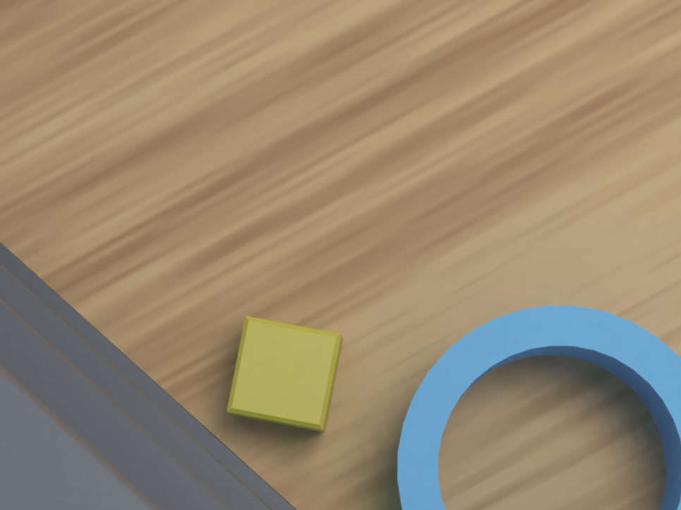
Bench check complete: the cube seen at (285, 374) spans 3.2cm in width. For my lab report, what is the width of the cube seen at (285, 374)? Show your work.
True size ~ 3.2 cm, as given
So the width is 3.2 cm.
